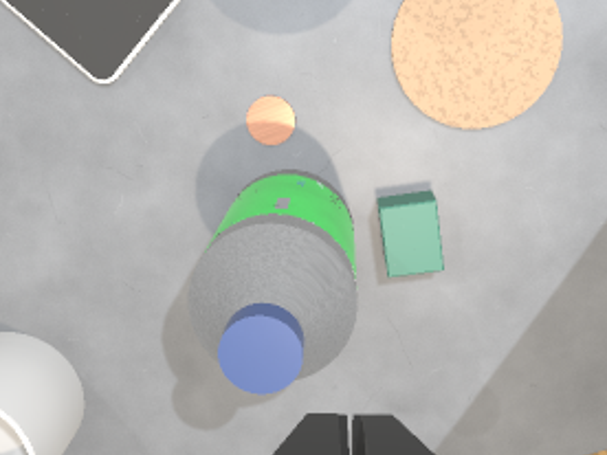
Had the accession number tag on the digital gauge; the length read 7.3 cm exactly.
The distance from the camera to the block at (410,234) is 41.6 cm.
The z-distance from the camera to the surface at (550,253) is 44.2 cm.
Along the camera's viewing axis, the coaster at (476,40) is 41.1 cm out.
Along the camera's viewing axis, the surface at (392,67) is 42 cm out.
